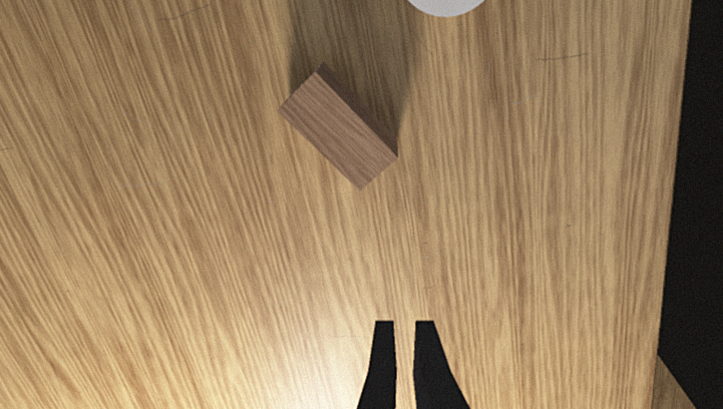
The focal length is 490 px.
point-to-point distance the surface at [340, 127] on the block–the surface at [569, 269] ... 21.1 cm.
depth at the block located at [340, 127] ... 29.6 cm.
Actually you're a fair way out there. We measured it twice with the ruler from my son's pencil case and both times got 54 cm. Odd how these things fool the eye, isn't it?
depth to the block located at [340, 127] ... 54 cm.
